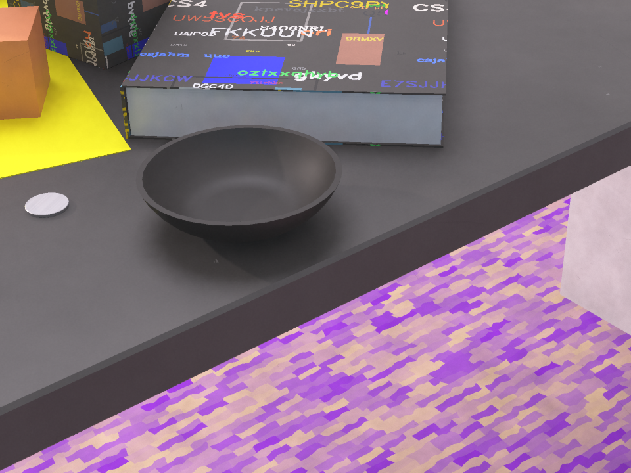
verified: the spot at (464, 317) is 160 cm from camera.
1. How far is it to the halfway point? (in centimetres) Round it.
80 cm
